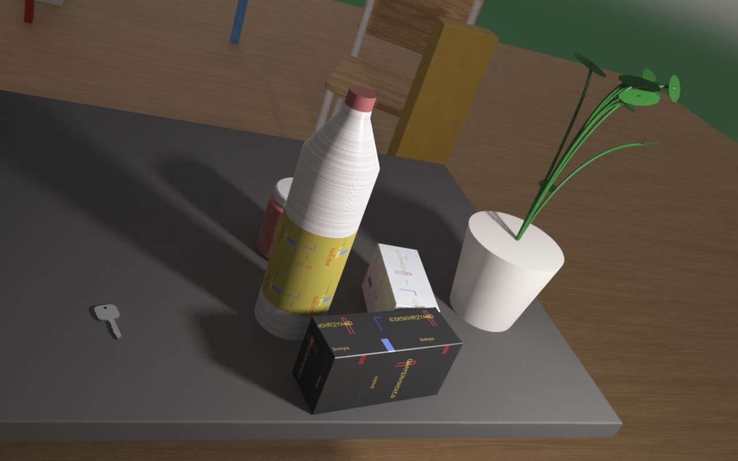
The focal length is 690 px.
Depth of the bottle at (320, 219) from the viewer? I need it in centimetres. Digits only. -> 74.6
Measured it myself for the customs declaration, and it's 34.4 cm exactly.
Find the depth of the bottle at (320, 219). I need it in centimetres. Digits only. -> 34.4
